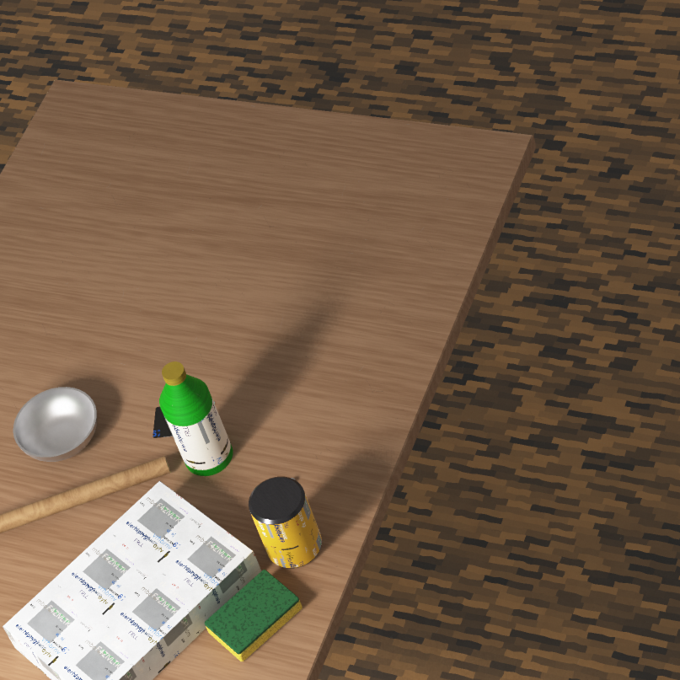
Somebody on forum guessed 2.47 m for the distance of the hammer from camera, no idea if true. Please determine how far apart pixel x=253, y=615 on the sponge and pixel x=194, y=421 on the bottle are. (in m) 0.27
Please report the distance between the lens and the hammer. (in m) 3.08
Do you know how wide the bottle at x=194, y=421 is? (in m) 0.07
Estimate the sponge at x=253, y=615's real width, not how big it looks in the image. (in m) 0.07
